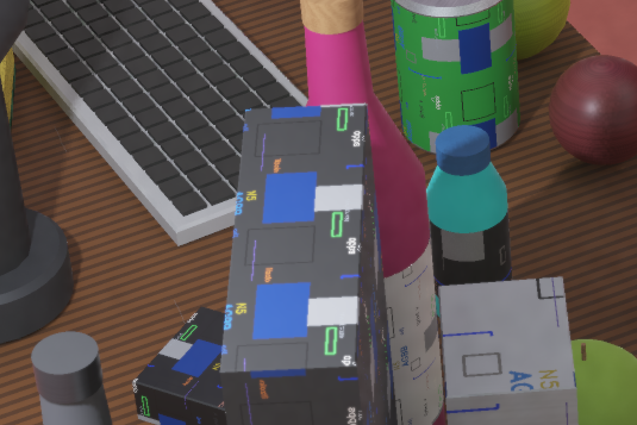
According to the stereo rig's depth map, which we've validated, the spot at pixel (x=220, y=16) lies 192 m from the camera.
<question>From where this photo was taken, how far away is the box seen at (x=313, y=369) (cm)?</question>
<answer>approx. 119.8 cm</answer>
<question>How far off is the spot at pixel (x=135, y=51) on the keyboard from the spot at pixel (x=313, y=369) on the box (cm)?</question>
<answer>approx. 72.1 cm</answer>
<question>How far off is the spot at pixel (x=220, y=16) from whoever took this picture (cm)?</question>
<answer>192 m can't be right. It looks like about 192 cm.</answer>
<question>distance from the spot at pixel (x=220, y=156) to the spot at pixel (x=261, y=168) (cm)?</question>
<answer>approx. 47.6 cm</answer>
